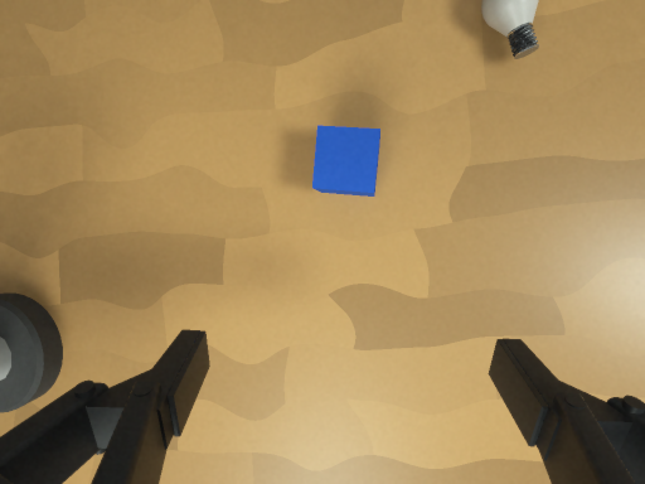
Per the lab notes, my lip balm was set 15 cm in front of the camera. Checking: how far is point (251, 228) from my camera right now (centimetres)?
About 26 cm.

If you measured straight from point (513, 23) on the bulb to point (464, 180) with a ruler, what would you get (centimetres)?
Roughly 9 cm.

